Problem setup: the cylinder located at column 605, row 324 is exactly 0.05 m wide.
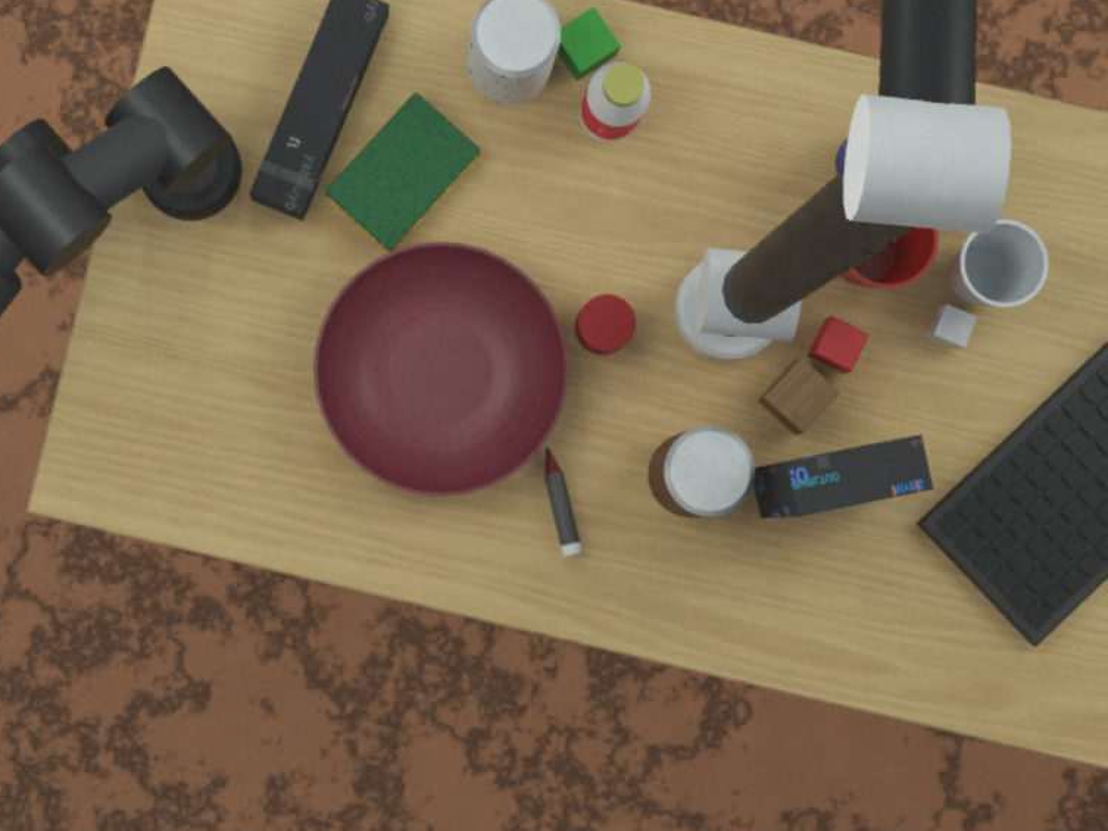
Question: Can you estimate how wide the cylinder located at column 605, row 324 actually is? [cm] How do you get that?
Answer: True span ≈ 5.0 cm, as given
No estimate is needed, so the answer is 5.0 cm.
